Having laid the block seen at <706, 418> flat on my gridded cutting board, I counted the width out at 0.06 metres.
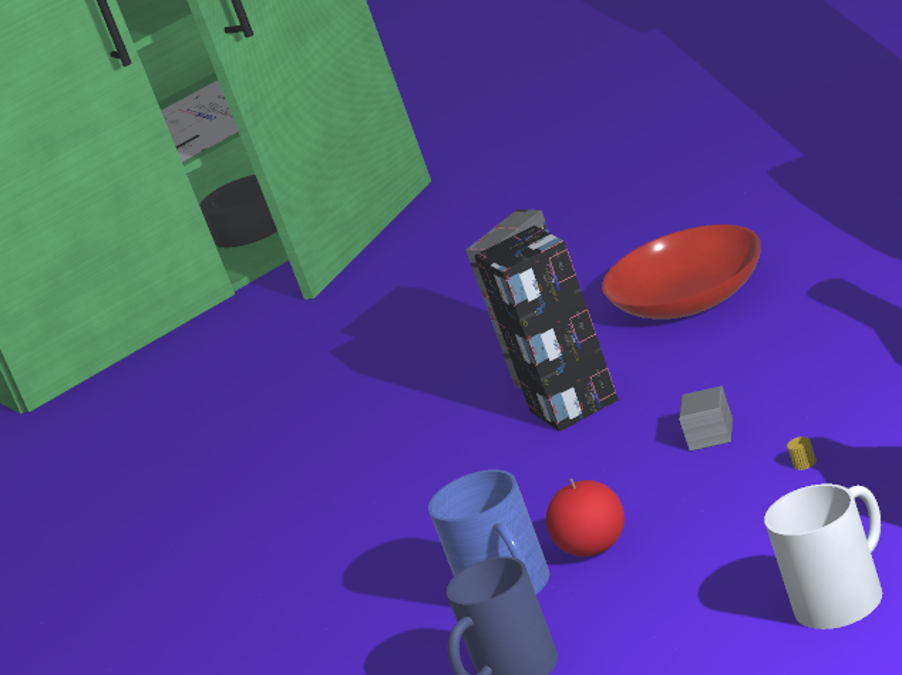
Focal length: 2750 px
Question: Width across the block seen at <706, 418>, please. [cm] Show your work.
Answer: True span: about 6.0 cm (from the question)
So the width is 6.0 cm.
